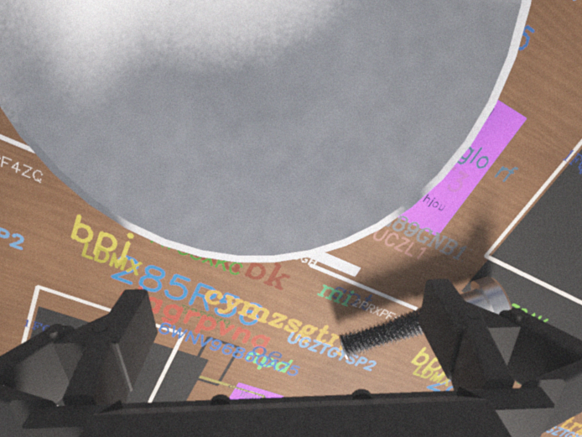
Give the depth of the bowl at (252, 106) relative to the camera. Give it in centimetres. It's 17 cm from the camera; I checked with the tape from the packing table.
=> 17
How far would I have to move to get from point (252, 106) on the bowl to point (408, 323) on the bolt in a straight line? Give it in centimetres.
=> 16.4
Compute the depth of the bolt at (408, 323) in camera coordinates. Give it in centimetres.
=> 22
